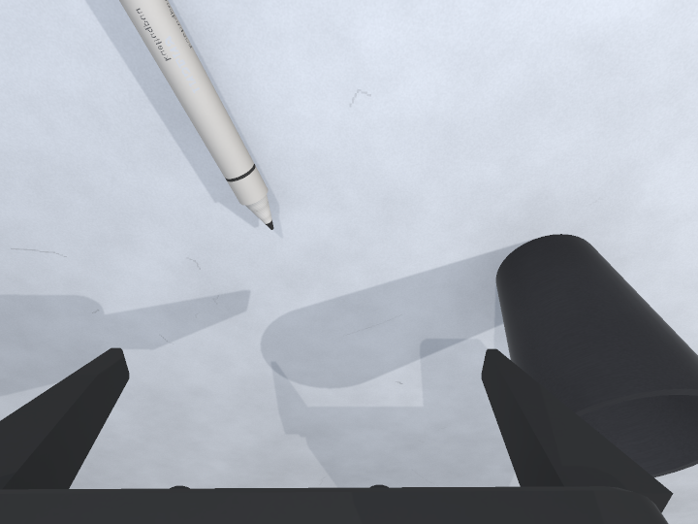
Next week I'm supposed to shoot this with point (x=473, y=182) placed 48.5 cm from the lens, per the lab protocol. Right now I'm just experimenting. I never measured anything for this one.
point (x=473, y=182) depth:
17 cm
